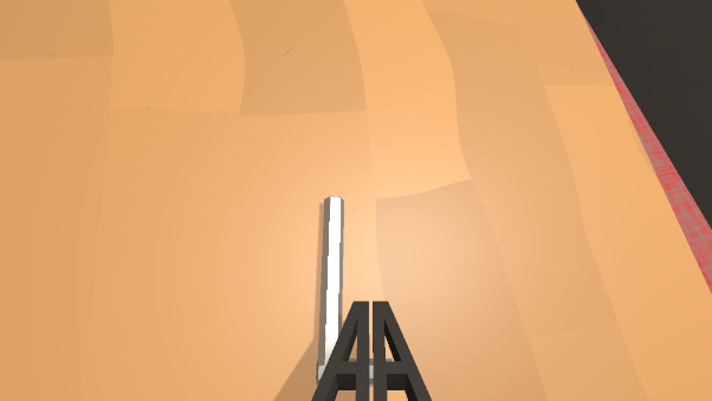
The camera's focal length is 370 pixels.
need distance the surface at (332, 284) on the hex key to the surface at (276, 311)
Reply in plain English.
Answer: Straight-line distance, the surface at (332, 284) on the hex key to the surface at (276, 311): 0.022 m.
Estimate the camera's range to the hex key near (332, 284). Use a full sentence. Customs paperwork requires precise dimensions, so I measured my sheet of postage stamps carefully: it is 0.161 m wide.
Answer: Measured from the camera, the hex key near (332, 284) is 0.127 m away.
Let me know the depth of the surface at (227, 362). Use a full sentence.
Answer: Along the camera's viewing axis, the surface at (227, 362) is 0.118 m out.
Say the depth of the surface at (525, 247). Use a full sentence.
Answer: Along the camera's viewing axis, the surface at (525, 247) is 0.155 m out.
